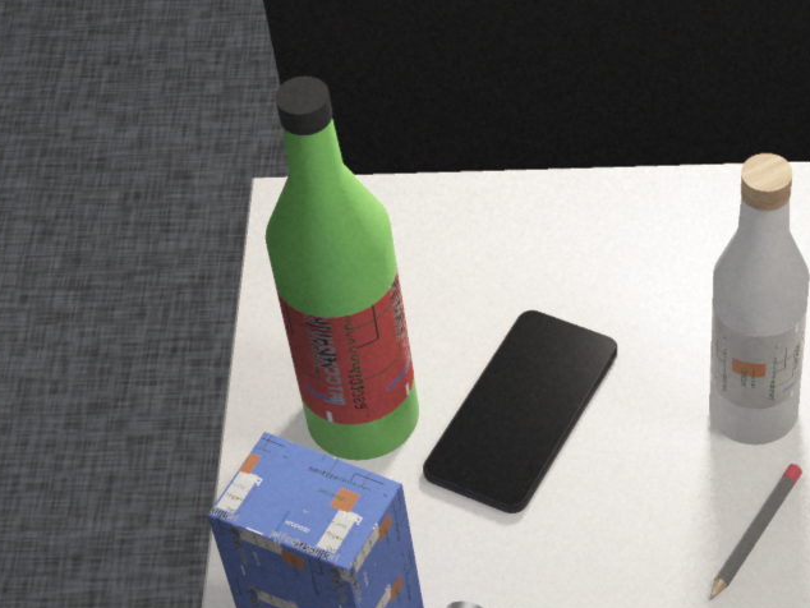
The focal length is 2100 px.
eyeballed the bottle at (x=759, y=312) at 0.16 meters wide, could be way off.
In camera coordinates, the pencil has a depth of 1.34 meters.
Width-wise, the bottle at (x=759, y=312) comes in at 0.06 meters.
